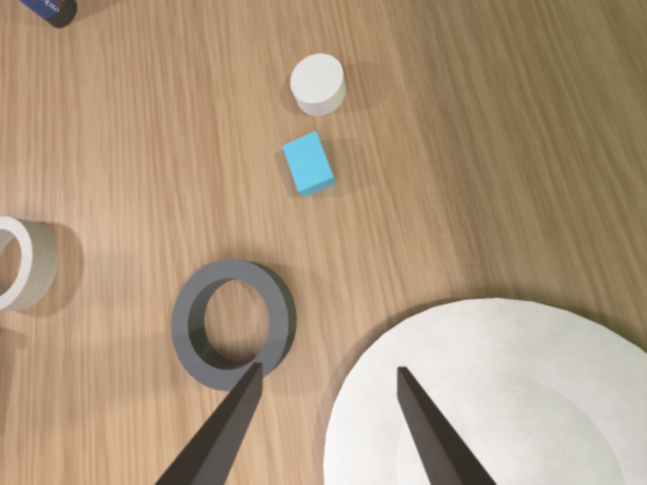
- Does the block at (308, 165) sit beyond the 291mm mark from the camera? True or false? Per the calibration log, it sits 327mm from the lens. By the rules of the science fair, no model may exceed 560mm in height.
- True.
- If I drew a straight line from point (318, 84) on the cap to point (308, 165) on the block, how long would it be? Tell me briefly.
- 101mm
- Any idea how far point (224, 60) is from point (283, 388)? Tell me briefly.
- Straight line: 450mm.
